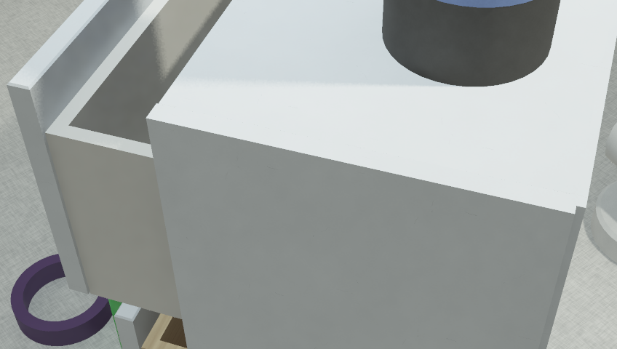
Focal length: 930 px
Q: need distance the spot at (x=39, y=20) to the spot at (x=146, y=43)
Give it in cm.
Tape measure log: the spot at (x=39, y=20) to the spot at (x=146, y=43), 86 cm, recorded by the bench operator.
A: It comes to 86 cm.
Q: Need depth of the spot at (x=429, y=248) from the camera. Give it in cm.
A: The camera is 37.9 cm from the spot at (x=429, y=248).
